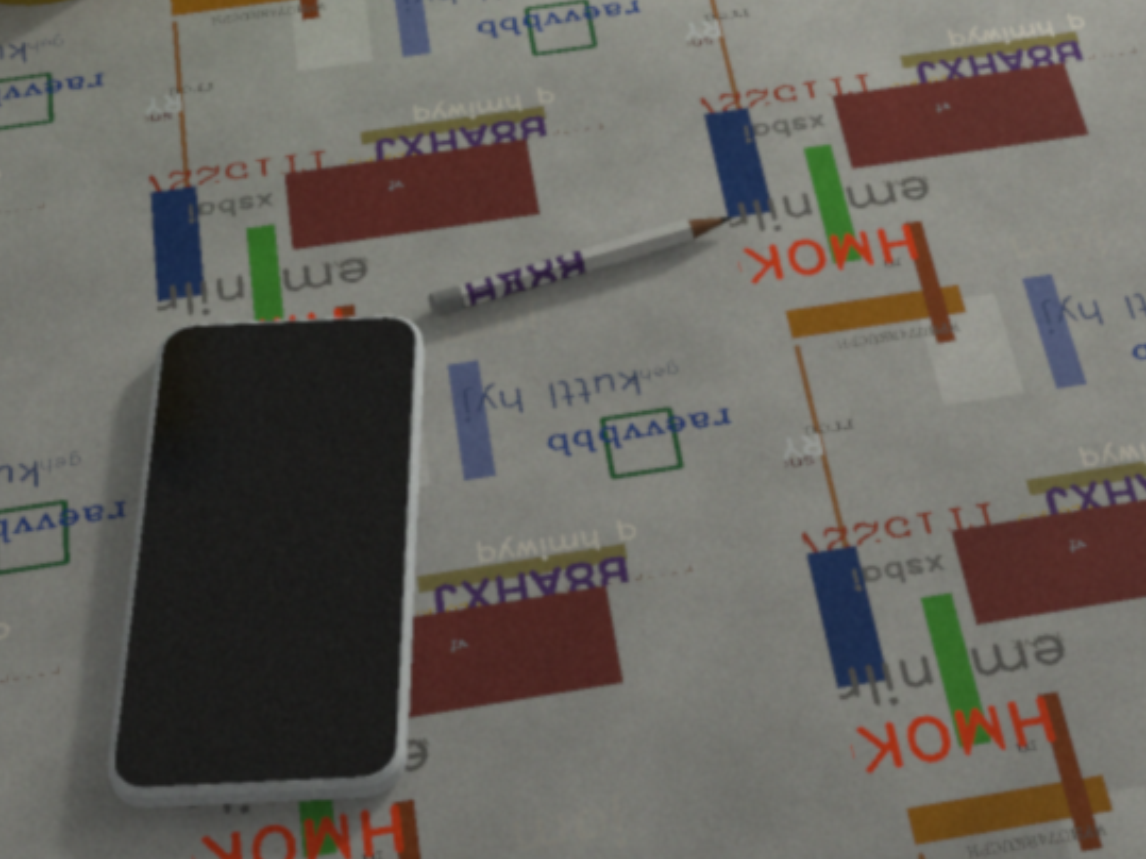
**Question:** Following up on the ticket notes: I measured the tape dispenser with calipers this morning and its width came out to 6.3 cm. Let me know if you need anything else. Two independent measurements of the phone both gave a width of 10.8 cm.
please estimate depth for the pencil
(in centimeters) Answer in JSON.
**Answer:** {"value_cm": 131.8}

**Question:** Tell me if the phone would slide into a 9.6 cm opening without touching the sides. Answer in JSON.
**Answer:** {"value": false}

